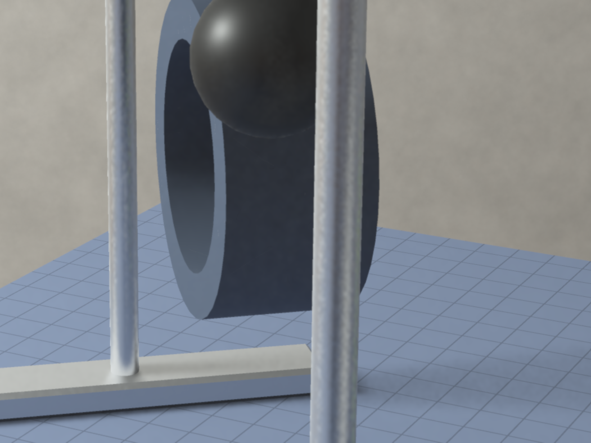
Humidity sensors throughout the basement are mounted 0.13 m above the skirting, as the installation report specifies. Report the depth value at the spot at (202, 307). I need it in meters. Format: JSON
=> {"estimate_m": 0.648}
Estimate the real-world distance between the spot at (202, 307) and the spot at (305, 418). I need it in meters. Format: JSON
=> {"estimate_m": 0.161}
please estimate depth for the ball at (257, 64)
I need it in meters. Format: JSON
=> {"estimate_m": 0.514}
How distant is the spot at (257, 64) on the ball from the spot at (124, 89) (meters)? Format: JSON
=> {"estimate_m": 0.26}
